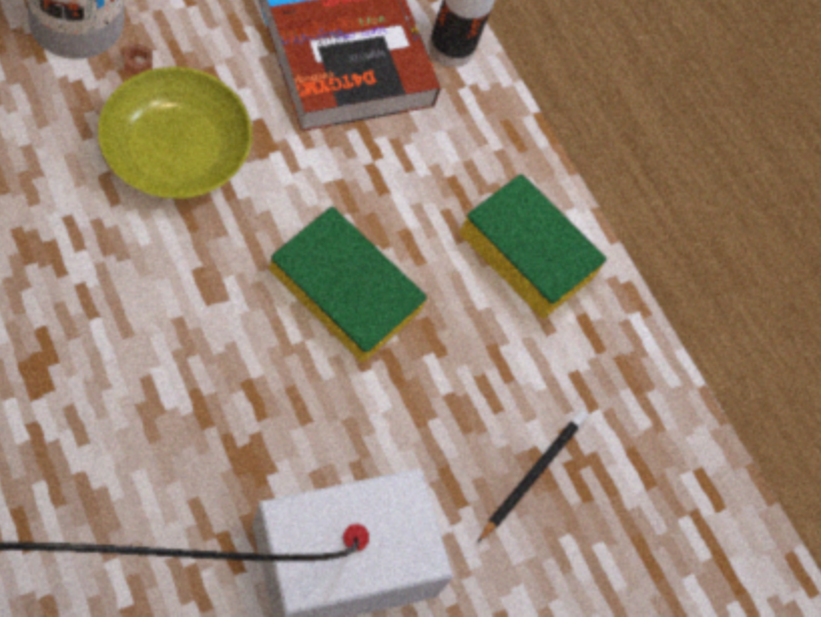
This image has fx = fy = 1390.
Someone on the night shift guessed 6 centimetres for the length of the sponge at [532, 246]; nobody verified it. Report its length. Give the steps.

Depth ≈ 117.1 cm
Edge pixels: (486, 199), (577, 290)
Span in the image = √((577 - 486)² + (290 - 199)²) = 129 px
Physical span = depth · span in the image / focal length = 117.1 · 129 / 1390 = 10.9 cm
